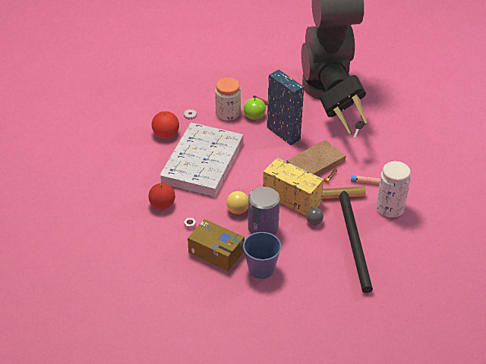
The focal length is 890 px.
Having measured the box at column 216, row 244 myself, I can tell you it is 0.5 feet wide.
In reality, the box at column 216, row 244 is 0.5 feet wide.
